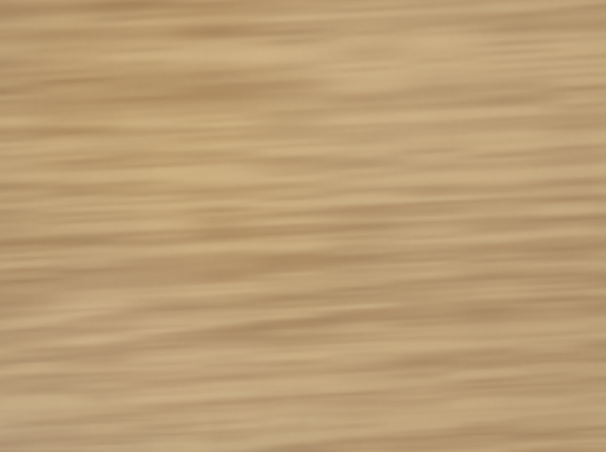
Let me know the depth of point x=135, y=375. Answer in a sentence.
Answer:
The distance between the lens and point x=135, y=375 is 6.1 in.
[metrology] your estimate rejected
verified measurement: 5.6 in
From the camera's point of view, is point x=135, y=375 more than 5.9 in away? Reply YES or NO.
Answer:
NO
